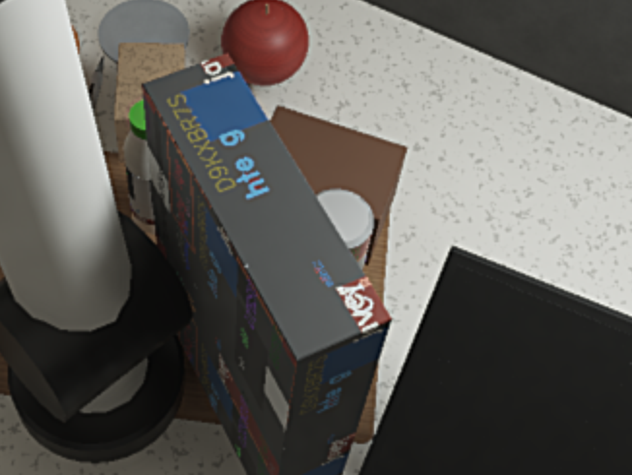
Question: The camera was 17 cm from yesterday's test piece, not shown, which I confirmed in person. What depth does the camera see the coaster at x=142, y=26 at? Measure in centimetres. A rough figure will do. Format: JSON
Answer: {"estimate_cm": 104}

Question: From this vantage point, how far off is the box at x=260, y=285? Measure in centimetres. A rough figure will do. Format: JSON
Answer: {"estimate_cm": 57}

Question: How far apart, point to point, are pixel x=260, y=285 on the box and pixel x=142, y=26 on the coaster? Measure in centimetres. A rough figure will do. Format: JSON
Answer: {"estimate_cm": 54}

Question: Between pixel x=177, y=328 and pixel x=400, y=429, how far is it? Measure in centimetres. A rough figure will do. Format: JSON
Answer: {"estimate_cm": 18}

